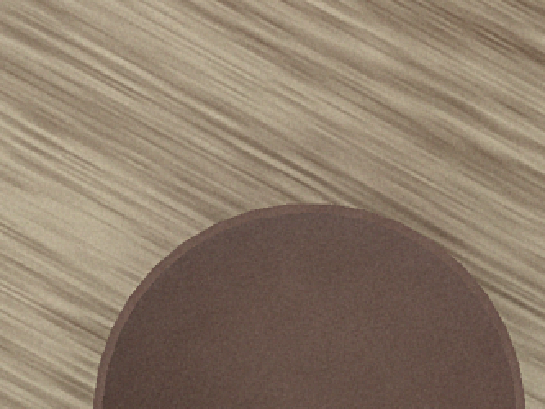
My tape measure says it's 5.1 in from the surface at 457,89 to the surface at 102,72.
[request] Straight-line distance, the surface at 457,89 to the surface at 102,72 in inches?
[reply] 5.1
